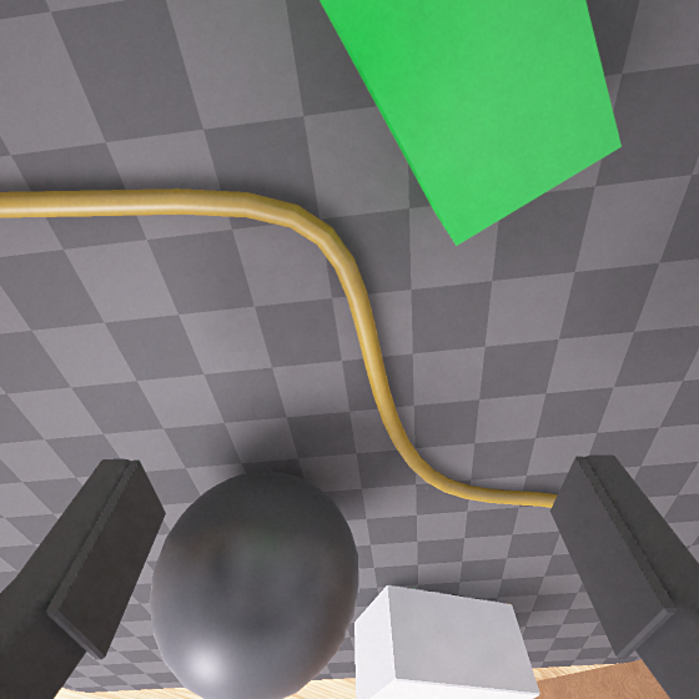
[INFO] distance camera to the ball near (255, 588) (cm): 10.3
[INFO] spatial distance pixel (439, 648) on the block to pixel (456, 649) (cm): 0.9
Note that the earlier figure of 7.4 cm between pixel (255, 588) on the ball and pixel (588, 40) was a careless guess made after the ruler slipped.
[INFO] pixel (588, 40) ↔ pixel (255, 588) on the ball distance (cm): 13.3
